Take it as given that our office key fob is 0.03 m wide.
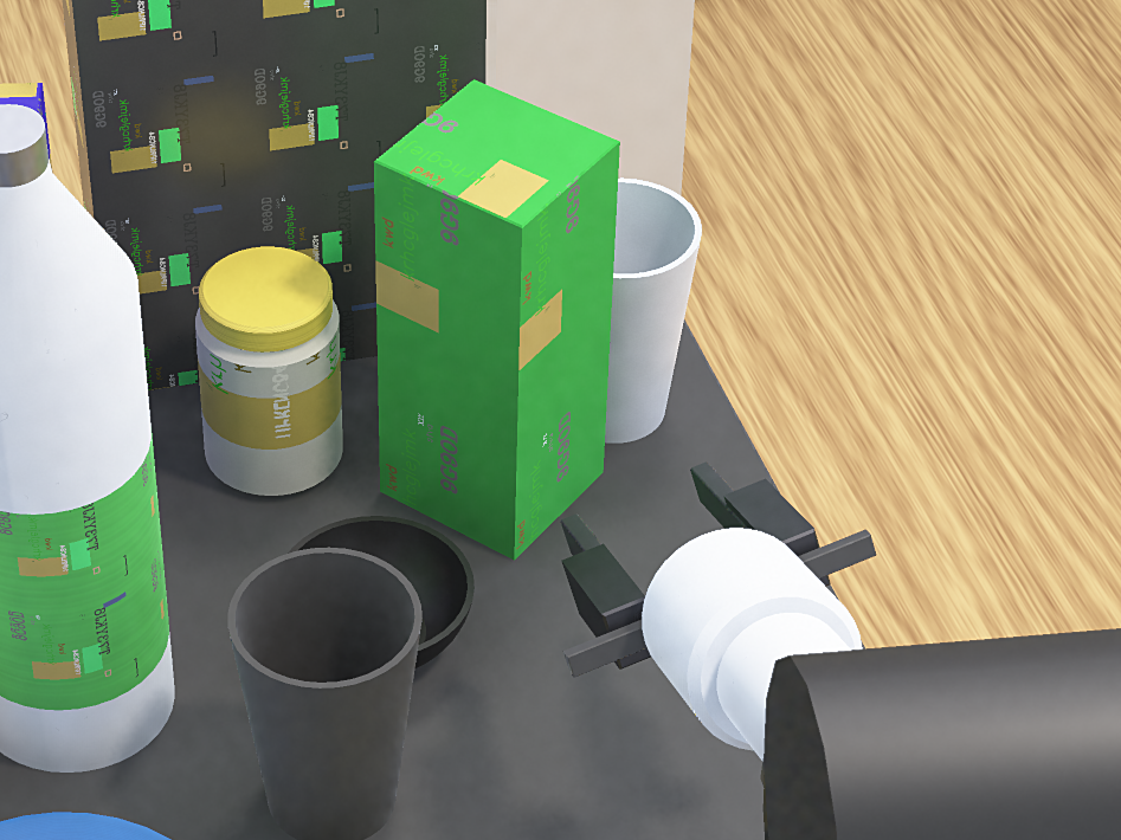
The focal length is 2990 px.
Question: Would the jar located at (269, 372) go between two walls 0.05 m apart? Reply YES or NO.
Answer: NO

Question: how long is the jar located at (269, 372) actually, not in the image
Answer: 0.12 m, roughly.

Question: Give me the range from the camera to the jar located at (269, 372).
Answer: It's 1.34 m away.

